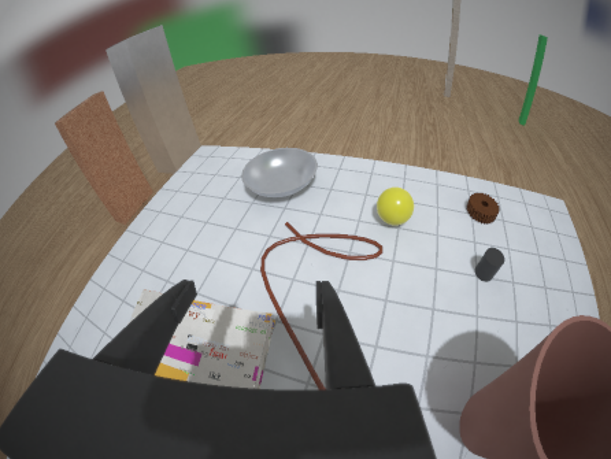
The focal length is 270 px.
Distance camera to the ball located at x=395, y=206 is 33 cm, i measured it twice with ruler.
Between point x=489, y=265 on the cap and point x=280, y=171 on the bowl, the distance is 36 cm.
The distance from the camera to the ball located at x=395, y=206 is 33 cm.
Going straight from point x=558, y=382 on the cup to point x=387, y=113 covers 302 cm.
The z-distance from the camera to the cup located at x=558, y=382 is 14 cm.
